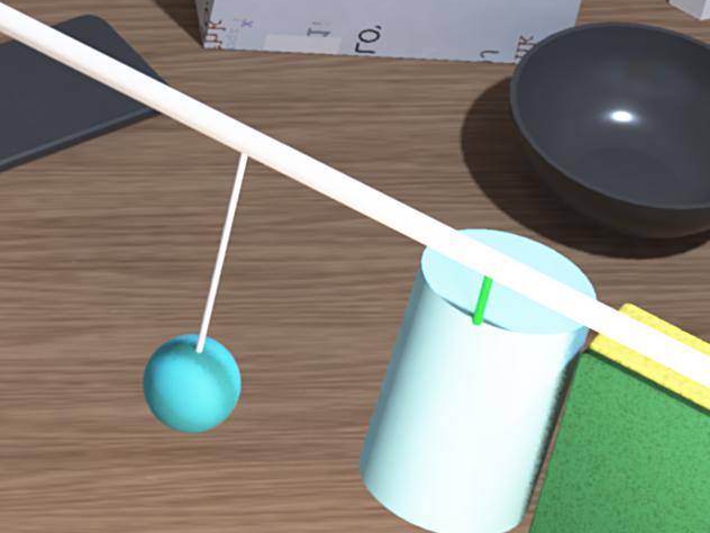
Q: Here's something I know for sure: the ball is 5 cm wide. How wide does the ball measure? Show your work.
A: Actual size = 5.0 cm (as stated)
So the width is 5.0 cm.
